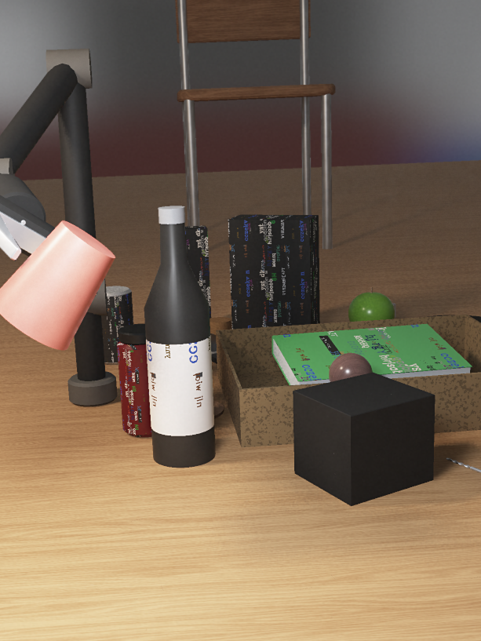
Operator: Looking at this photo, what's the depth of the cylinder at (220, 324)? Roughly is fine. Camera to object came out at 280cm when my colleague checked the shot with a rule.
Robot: 280cm
